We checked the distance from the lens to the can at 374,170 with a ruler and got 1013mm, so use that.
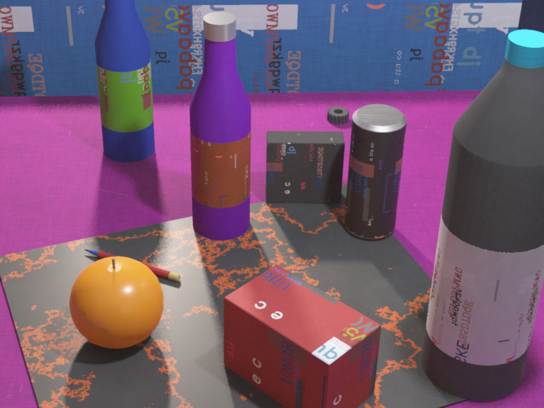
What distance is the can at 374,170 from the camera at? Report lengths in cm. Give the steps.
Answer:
Distance from the camera ≈ 101.3 cm (given)
Answer: 101.3 cm
